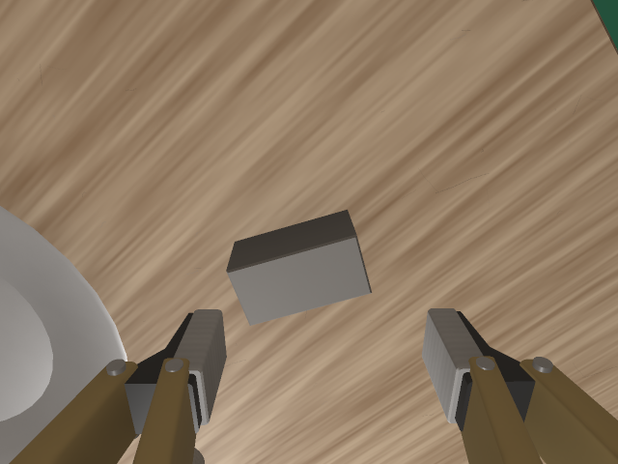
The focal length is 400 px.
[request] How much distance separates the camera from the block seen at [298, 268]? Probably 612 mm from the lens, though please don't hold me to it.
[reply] About 177 mm.
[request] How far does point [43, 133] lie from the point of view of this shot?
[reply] About 179 mm.
